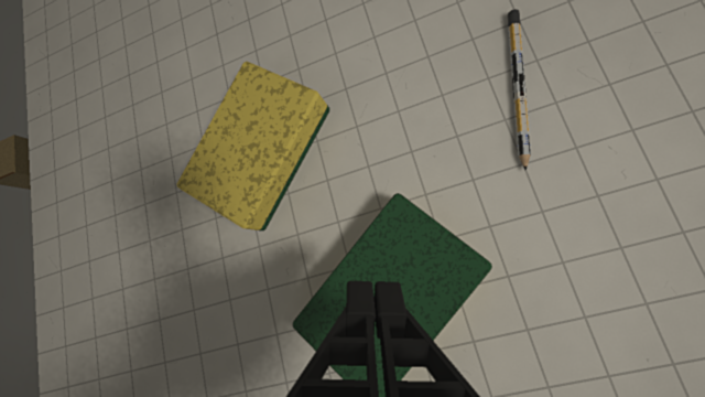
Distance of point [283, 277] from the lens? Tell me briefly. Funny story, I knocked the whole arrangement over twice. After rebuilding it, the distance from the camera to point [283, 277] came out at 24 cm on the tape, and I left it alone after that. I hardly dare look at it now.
Relative to the camera, point [283, 277] sits at a depth of 24 cm.
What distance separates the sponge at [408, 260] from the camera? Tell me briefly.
Measured from the camera, the sponge at [408, 260] is 19.5 cm away.
